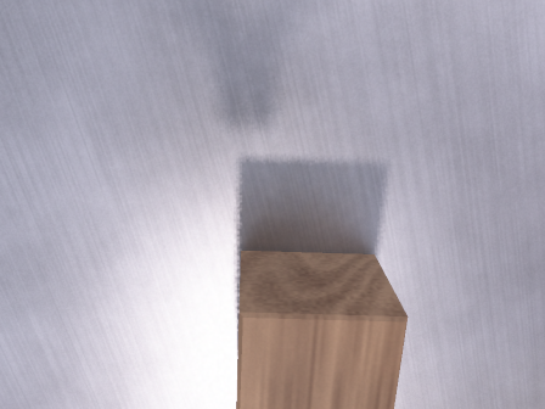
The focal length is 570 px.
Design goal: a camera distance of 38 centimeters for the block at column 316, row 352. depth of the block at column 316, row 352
about 19 centimeters

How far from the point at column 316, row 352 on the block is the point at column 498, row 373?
about 11.6 centimeters

